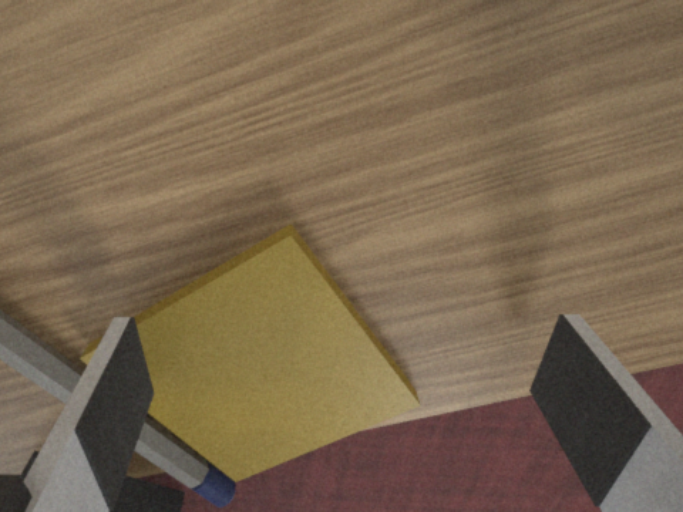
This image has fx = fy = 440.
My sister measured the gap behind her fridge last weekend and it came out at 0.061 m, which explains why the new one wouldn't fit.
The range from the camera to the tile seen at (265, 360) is 0.104 m.
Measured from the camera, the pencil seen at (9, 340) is 0.092 m away.
